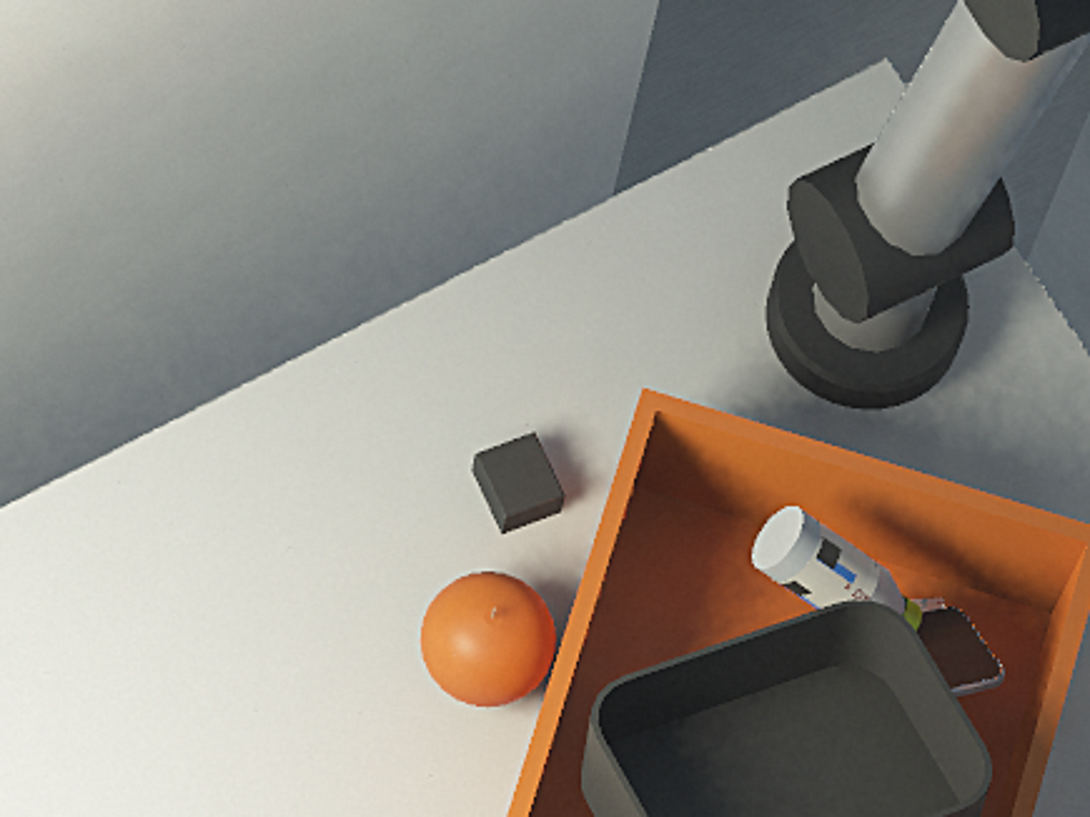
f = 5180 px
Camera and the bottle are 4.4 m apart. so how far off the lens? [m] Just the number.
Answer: 4.4
